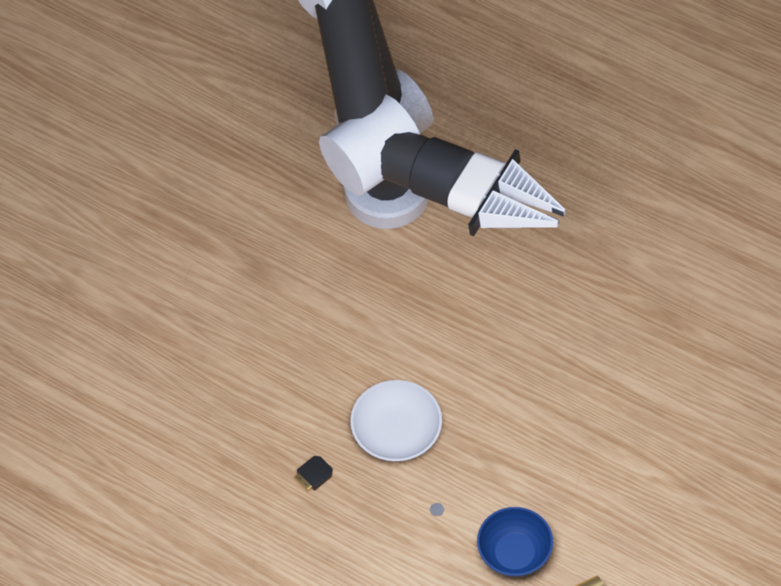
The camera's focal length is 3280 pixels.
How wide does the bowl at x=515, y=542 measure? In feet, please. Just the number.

0.3

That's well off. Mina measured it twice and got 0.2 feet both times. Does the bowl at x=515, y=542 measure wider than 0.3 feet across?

no

